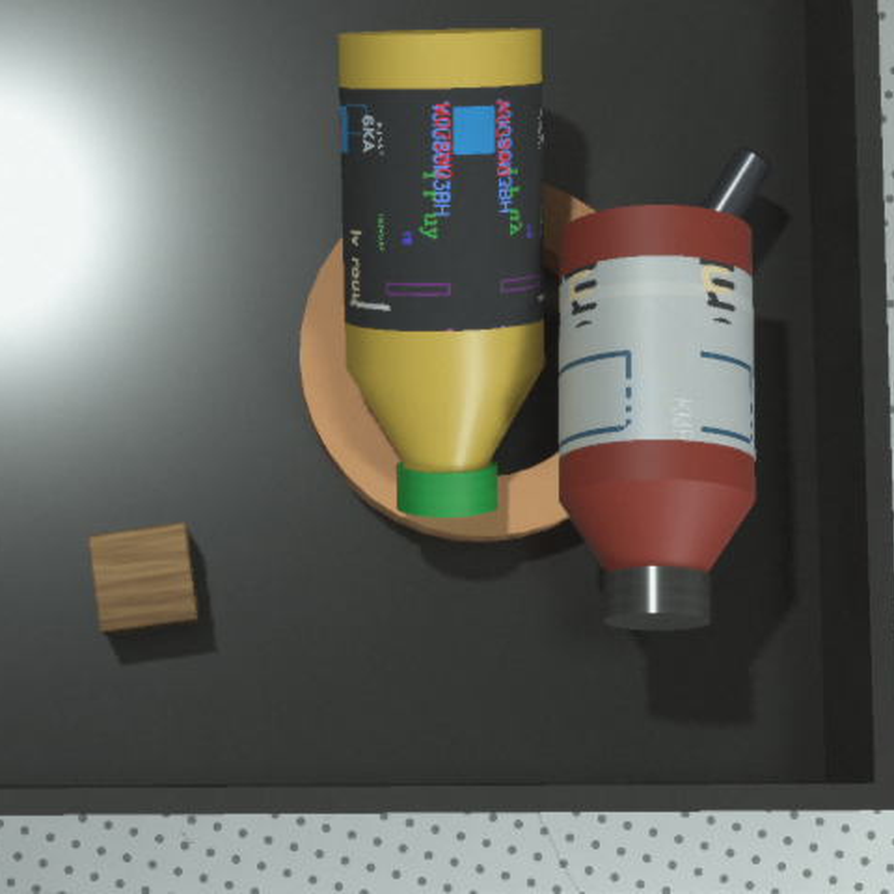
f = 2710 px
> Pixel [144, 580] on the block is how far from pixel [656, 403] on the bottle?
Around 167mm
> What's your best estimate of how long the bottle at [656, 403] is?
Around 119mm
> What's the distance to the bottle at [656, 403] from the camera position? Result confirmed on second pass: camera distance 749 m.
749 m can't be right. It looks like about 749mm.
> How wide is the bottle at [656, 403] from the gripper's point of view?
Around 54mm
